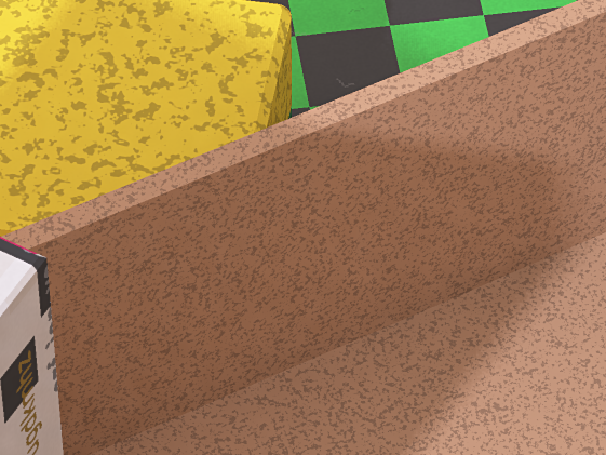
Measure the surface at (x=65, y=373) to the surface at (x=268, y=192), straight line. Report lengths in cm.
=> Approximately 5.5 centimetres
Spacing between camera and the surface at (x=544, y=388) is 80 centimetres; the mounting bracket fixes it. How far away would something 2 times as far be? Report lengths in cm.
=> 160 centimetres
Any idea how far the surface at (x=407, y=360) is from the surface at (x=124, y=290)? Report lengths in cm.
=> Approximately 7.7 centimetres
